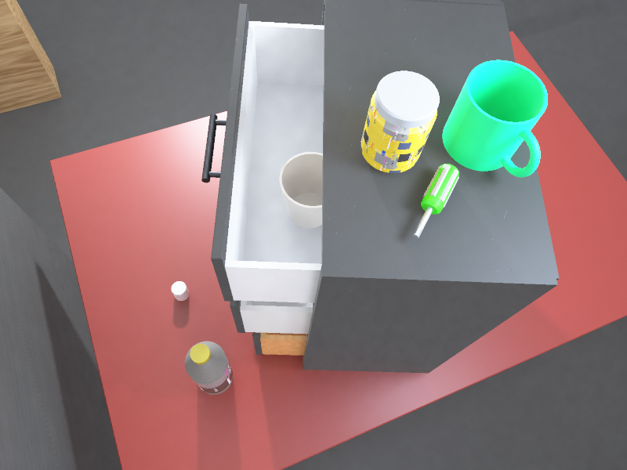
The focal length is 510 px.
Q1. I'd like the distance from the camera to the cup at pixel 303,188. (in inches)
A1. ~29.1 inches.

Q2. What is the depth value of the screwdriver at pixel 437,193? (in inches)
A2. ~21.5 inches.

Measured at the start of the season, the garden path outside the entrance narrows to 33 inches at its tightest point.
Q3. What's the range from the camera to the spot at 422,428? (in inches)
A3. ~65.2 inches.

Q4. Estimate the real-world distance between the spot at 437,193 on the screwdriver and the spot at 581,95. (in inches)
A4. ~84.9 inches.

